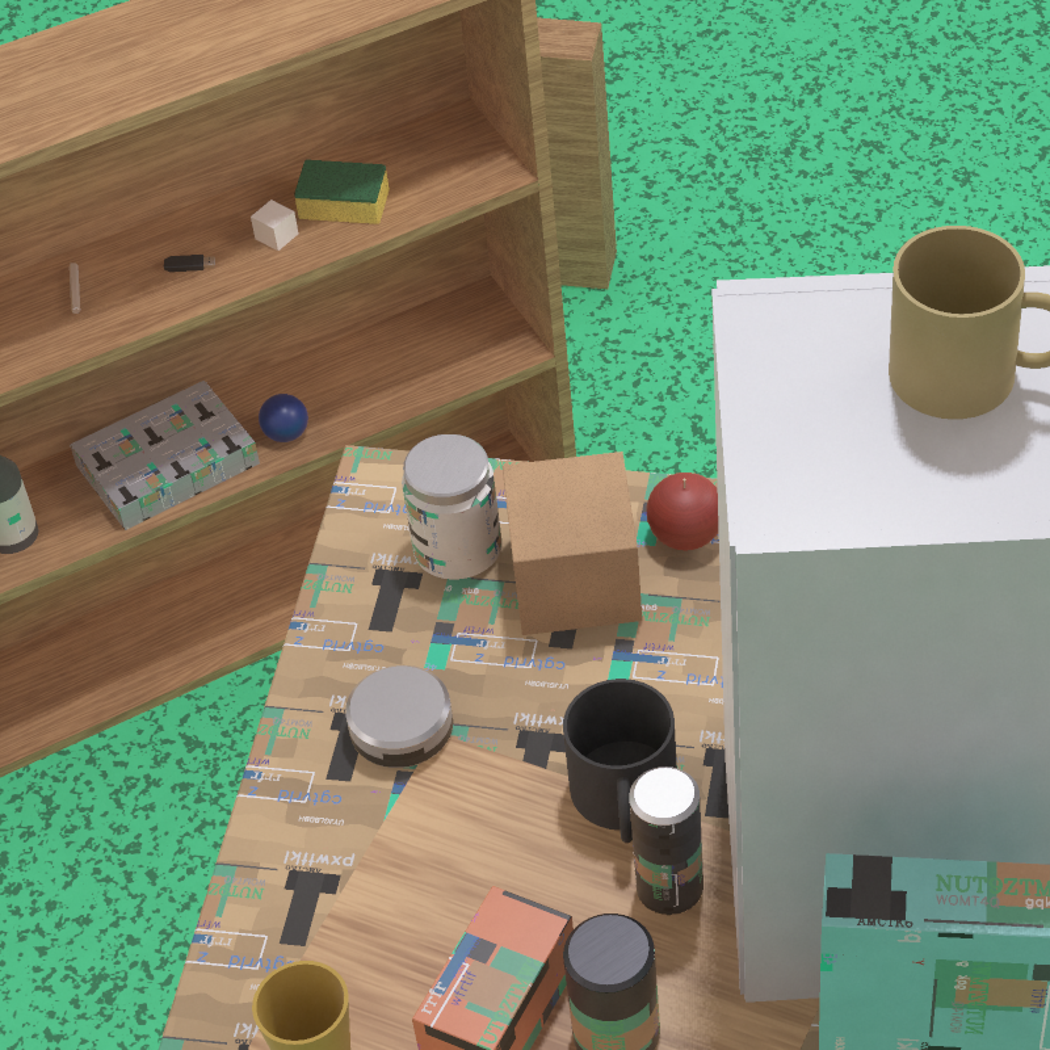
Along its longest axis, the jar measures 0.13 metres.
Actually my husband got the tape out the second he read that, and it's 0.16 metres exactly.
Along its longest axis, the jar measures 0.16 metres.
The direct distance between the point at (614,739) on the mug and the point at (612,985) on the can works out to 0.4 metres.
